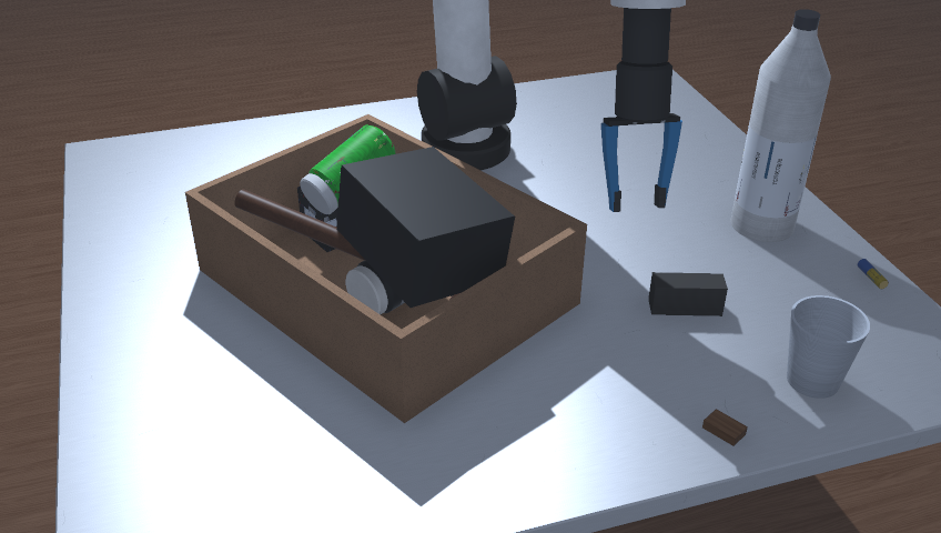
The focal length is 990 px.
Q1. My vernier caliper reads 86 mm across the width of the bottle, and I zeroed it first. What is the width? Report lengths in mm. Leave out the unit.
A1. 86

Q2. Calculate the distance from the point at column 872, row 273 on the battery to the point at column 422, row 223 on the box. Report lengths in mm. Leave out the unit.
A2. 615

